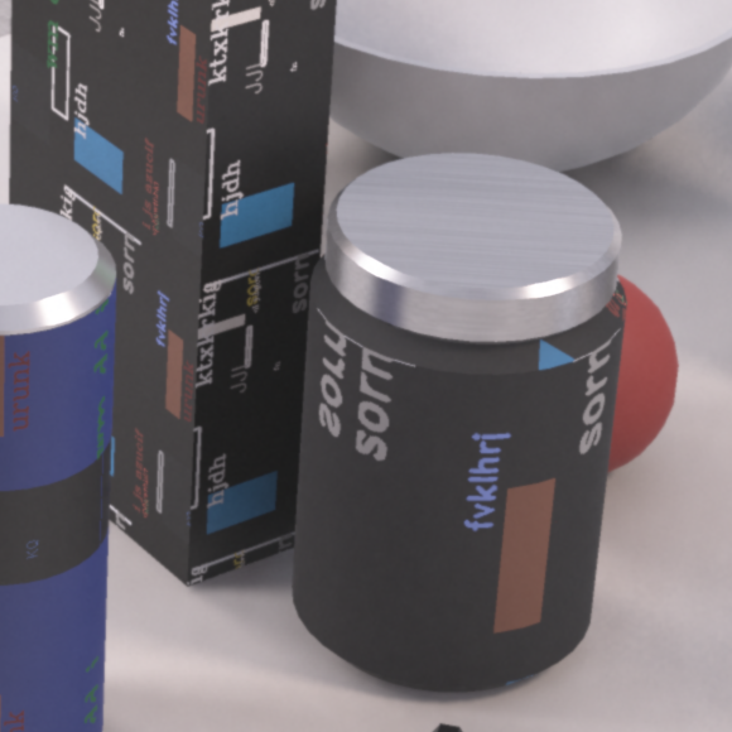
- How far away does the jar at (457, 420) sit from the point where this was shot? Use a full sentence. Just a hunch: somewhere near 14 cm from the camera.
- The camera depth at the jar at (457, 420) is 82.8 cm.
